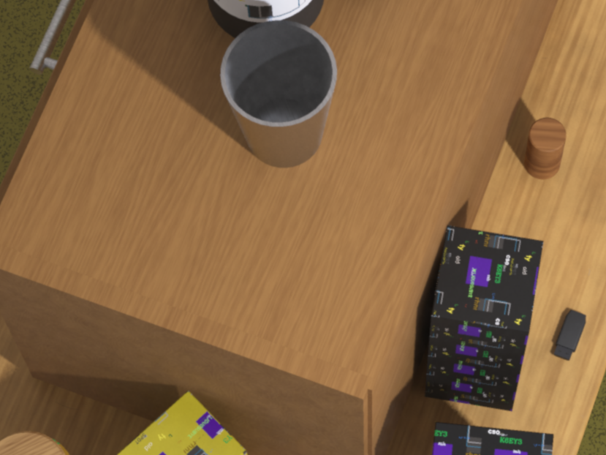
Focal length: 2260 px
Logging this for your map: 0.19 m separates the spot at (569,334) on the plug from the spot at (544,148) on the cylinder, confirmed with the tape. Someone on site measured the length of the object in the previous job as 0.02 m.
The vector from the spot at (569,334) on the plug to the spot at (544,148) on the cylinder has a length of 0.19 m.
